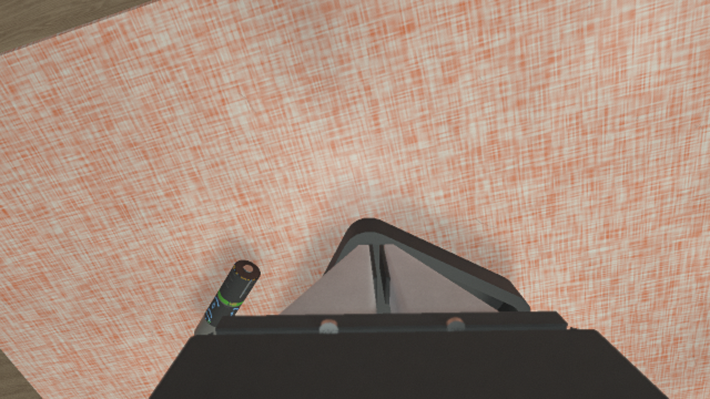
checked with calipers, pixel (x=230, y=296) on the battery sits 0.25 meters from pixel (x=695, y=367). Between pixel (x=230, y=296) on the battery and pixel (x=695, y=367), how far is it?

It comes to 0.25 meters.

